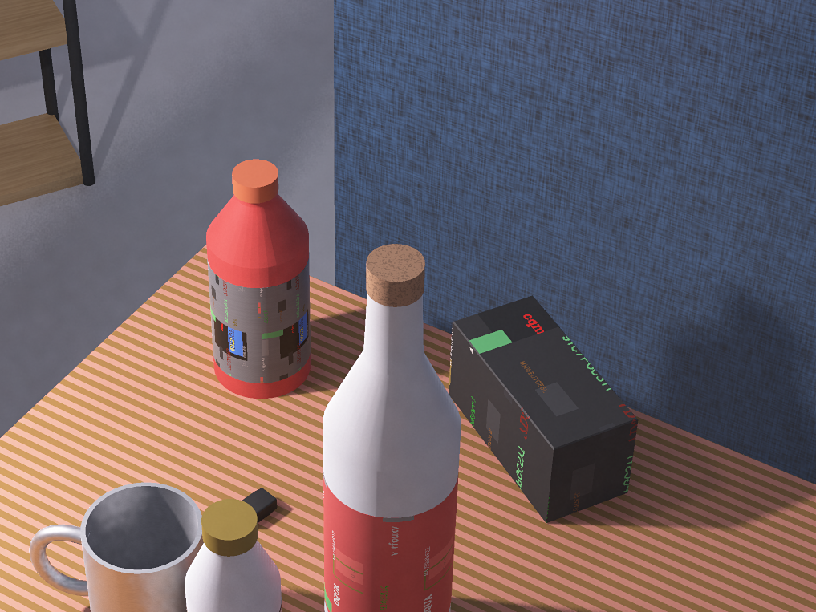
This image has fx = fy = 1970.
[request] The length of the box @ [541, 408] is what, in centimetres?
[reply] 15.3 centimeters.
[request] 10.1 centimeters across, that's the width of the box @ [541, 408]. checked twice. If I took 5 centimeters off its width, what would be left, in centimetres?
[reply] 5.1 centimeters.
